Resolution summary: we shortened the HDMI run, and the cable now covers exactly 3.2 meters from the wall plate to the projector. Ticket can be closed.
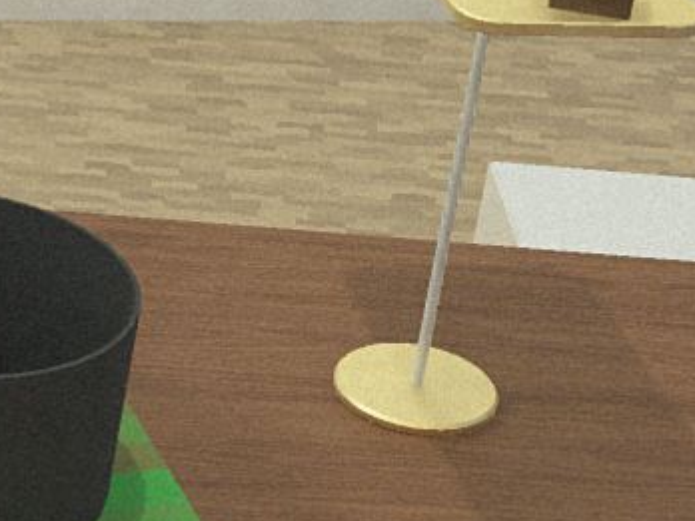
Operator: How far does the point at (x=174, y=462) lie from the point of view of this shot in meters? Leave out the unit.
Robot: 1.8
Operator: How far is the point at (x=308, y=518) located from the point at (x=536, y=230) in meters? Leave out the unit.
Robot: 1.24
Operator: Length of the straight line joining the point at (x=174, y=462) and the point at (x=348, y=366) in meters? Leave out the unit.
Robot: 0.15
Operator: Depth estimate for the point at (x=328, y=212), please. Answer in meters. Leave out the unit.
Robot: 4.08
